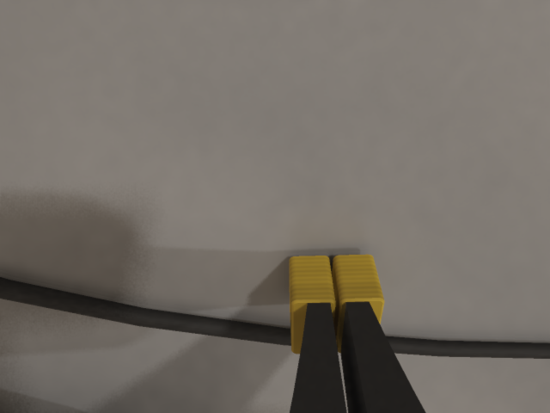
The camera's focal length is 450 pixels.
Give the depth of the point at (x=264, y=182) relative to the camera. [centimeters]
9.8 cm

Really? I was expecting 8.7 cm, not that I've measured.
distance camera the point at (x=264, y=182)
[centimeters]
9.8 cm

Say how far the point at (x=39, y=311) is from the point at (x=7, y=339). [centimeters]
1.8 cm

